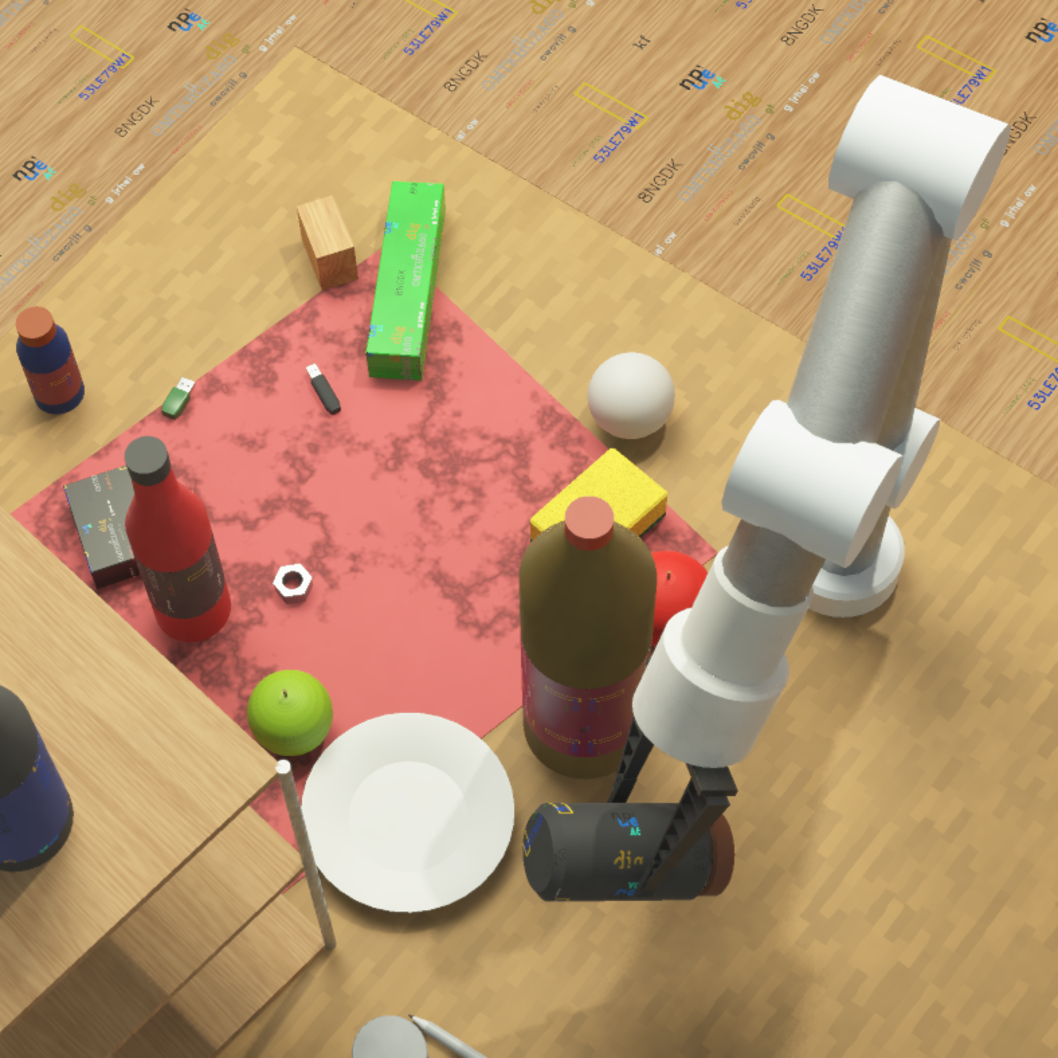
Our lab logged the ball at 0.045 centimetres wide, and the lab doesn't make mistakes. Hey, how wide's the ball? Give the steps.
0.045 centimetres can't be right, so I'll go by the picture.
Depth: about 171.7 cm
Opposite edges: (588, 396), (674, 396)
Size in the image = 674 - 588 = 86 px
Focal length: about 2250 px
True size = depth * size in the image / focal length = 171.7 * 86 / 2250 = 6.6 cm
